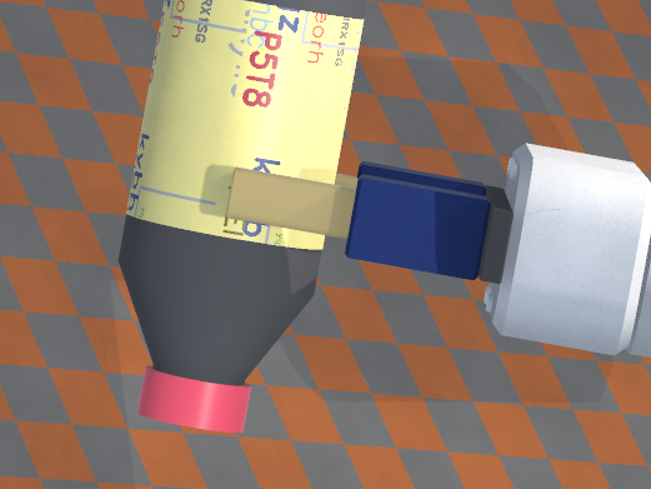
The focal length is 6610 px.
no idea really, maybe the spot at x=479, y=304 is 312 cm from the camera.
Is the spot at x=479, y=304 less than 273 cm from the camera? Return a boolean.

True

